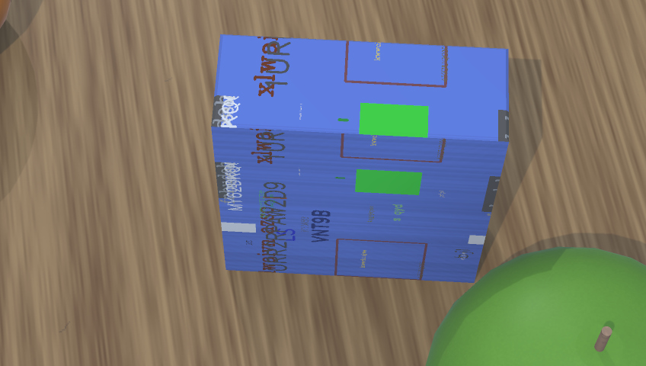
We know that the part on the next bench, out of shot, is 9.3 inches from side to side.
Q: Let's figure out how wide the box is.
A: ~3 inches.
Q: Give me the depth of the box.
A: ~15.5 inches.
